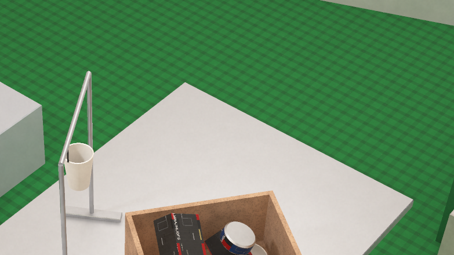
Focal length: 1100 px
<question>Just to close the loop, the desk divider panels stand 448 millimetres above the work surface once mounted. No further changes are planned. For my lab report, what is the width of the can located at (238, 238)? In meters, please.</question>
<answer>Probably around 0.08 m.</answer>
